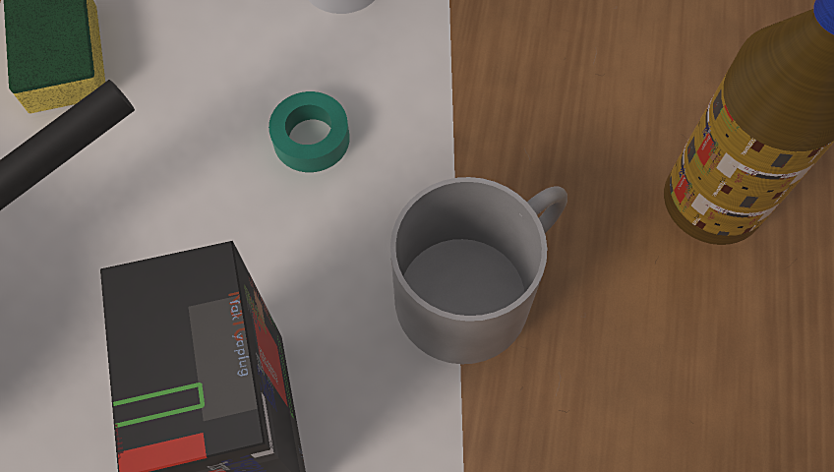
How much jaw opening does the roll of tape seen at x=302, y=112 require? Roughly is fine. 5 centimetres
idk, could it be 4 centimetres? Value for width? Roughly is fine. 5 centimetres
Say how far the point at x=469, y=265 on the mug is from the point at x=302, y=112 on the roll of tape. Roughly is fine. 16 centimetres
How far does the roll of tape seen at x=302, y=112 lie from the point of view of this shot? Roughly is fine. 59 centimetres
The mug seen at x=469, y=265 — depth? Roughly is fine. 55 centimetres
